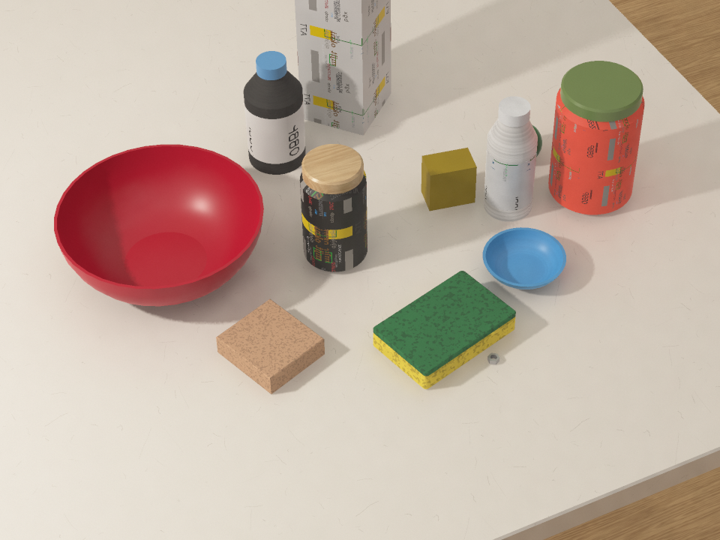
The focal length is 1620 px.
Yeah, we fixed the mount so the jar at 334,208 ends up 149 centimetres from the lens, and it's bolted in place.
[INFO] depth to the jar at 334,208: 149 centimetres.
